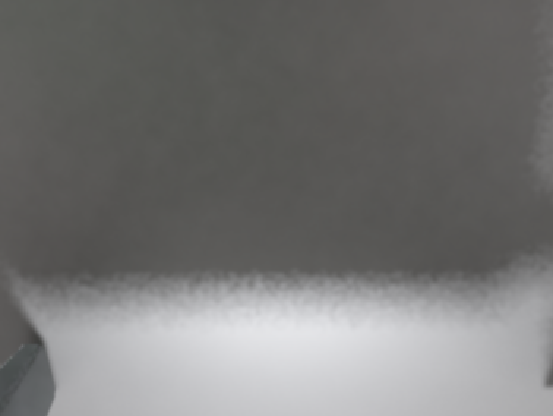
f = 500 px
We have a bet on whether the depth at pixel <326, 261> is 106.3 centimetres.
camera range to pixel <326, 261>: 8.6 centimetres
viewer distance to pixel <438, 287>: 9 centimetres
